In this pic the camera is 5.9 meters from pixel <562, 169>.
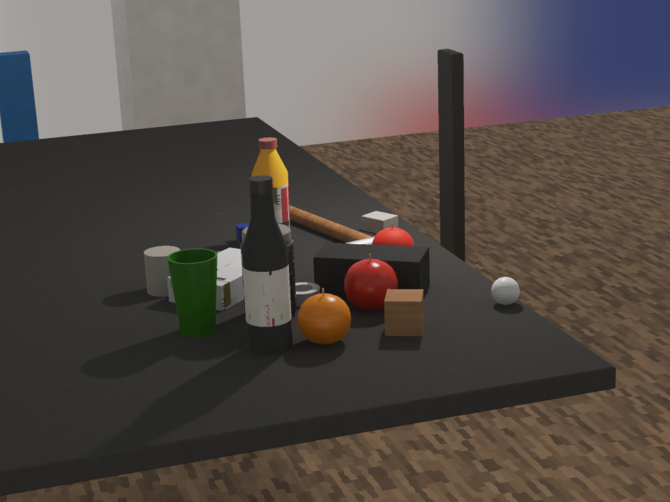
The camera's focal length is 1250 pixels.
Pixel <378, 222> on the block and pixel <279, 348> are 0.6 meters apart.
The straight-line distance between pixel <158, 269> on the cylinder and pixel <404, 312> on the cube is 0.4 meters.
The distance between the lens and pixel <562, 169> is 5.9 meters.
